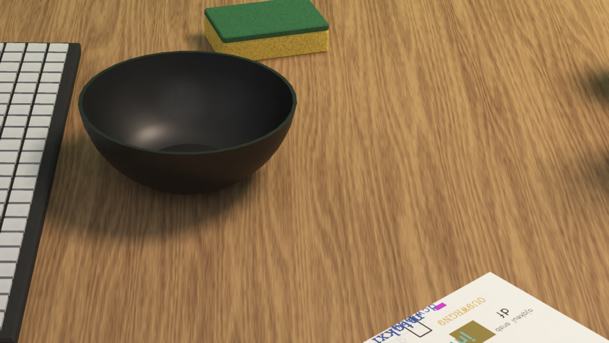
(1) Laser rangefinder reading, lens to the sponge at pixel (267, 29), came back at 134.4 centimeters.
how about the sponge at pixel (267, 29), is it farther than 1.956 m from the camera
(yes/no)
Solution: no
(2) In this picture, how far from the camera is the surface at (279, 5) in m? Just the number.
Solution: 1.388
